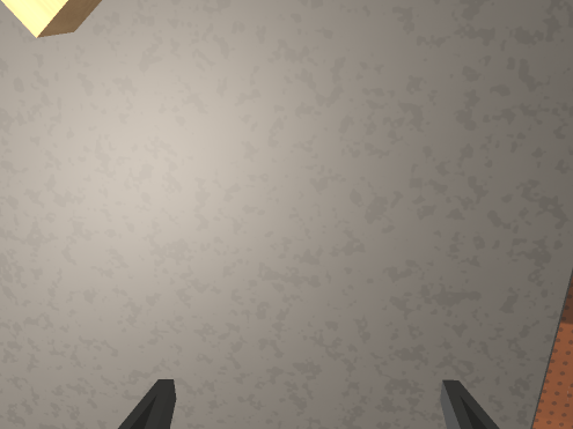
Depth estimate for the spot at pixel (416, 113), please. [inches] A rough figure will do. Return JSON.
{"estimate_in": 14}

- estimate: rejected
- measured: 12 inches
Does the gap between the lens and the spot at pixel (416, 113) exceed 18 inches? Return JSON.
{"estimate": false}

